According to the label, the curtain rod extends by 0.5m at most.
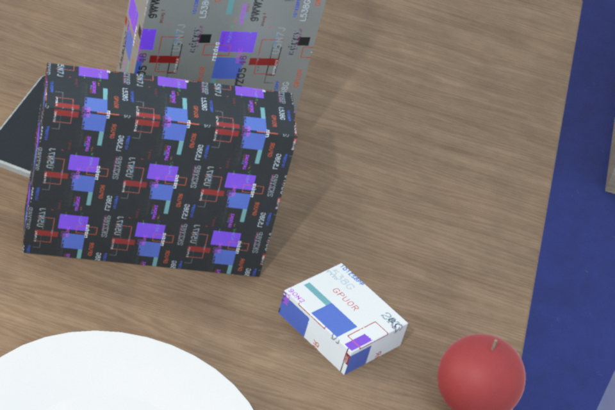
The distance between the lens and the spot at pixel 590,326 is 2.7m.
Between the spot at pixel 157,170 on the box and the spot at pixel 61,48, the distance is 0.3m.
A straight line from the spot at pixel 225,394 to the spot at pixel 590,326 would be 1.4m long.
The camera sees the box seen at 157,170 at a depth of 1.5m.
